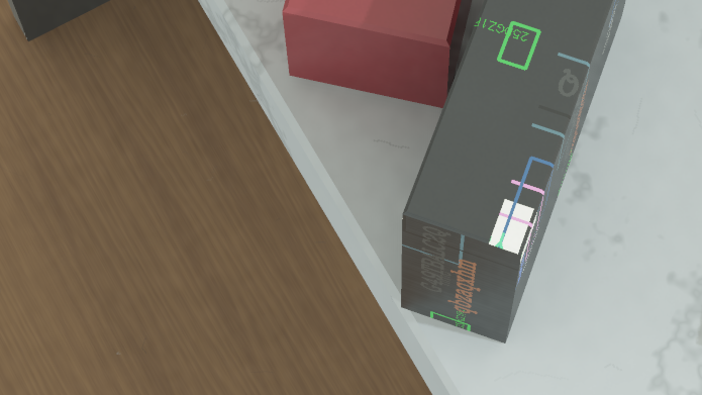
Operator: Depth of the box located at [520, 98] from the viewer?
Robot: around 48cm
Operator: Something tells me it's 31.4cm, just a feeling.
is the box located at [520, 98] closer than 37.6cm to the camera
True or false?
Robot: false
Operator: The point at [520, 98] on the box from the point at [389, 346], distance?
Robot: around 75.4cm
